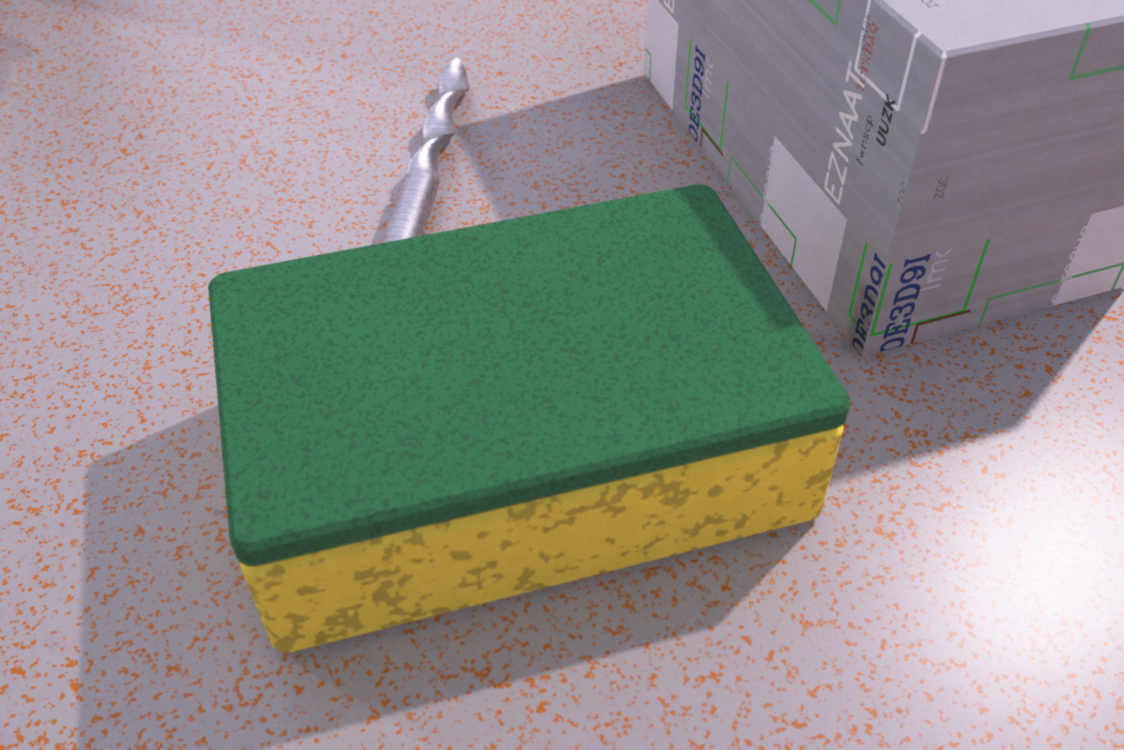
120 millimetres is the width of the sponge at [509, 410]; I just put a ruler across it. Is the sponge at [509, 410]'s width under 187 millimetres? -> yes
